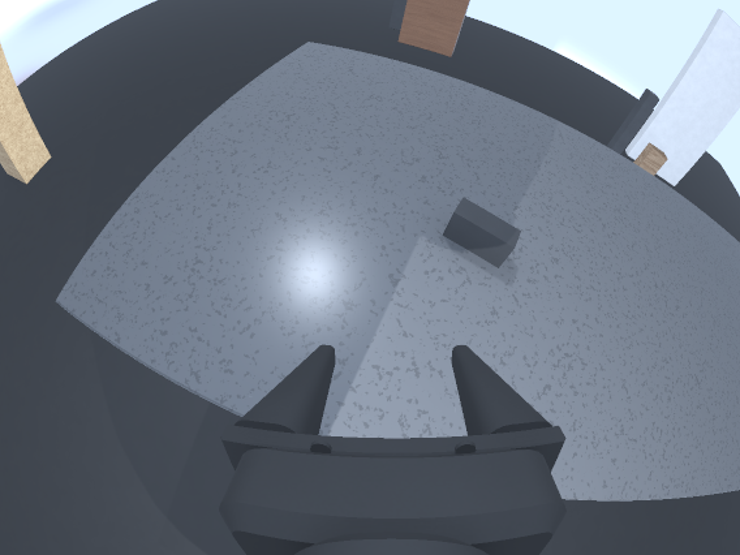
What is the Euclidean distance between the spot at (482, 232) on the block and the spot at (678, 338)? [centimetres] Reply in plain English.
Estimated: 34.3 centimetres.

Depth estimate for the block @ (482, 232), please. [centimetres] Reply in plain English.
Approximately 31 centimetres.

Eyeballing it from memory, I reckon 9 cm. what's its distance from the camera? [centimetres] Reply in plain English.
That's 31 centimetres.

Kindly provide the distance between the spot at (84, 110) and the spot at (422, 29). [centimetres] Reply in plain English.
256.7 centimetres

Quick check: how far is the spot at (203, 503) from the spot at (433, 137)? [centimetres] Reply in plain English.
About 100.6 centimetres.

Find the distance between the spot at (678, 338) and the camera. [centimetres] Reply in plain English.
About 31.9 centimetres from the camera.

